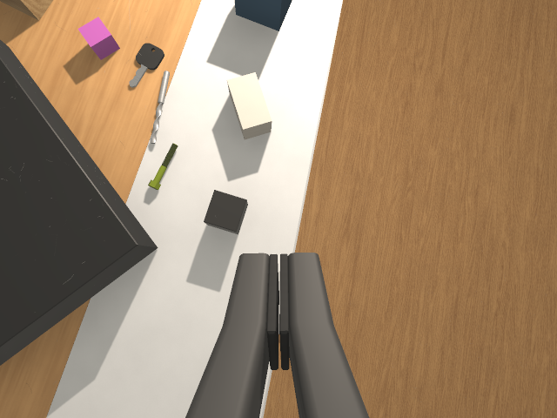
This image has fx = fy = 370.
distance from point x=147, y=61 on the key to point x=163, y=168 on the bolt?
11 centimetres.
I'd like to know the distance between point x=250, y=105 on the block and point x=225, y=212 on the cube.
9.9 centimetres.
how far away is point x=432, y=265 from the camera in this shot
118.6 centimetres.
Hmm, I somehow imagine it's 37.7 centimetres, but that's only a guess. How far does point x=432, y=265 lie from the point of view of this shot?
118.6 centimetres.
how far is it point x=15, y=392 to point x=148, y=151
23.5 centimetres.
